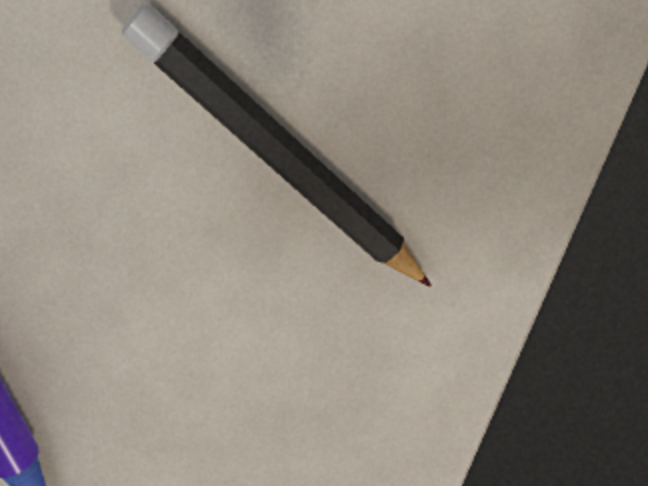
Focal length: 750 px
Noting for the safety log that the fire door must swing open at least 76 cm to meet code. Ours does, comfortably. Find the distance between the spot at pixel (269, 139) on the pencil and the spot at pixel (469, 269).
around 7.4 cm
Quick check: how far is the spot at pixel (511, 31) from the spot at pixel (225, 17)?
around 7.2 cm
